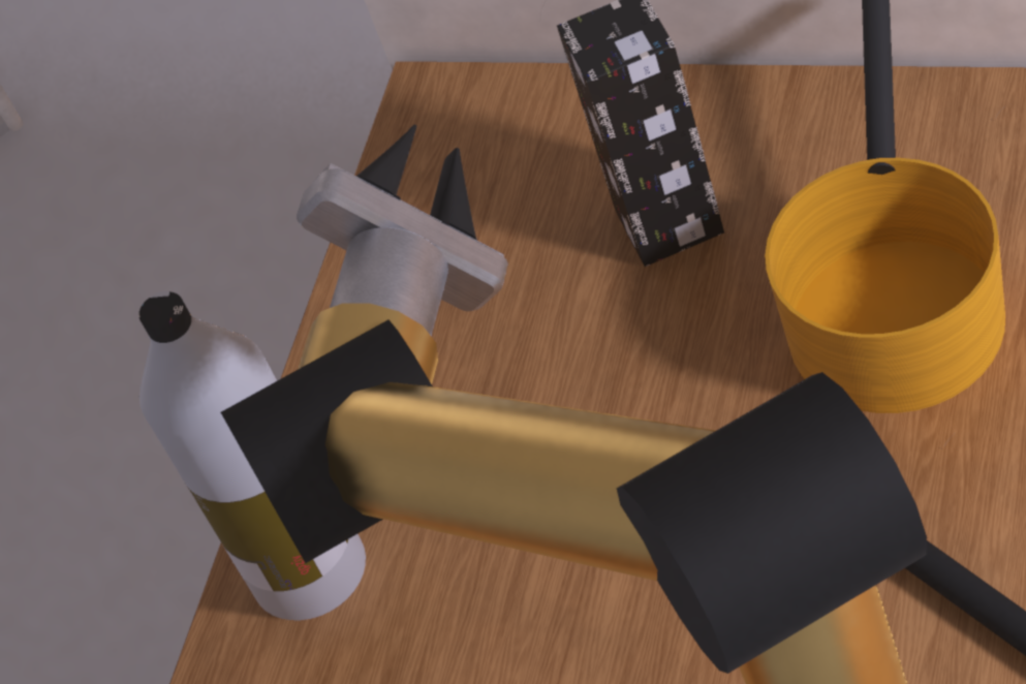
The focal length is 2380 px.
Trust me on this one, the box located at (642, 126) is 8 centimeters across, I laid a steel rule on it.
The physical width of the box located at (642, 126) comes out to 8 centimeters.
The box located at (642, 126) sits 185 centimeters from the camera.
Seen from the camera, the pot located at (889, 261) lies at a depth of 191 centimeters.
